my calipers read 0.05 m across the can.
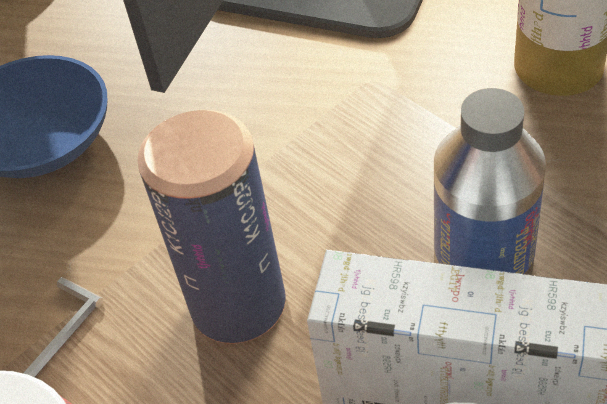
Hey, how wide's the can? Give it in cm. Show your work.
True size ≈ 5.0 cm (given)
So the width is 5.0 cm.
